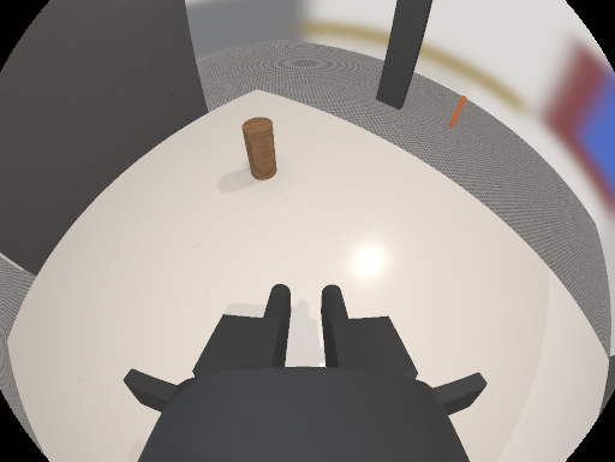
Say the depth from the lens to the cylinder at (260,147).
Around 203 mm.
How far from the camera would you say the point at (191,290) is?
About 176 mm from the camera.
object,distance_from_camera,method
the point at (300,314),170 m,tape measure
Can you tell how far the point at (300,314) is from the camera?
It looks closer to 171 mm, so I'd double-check that 170 m.
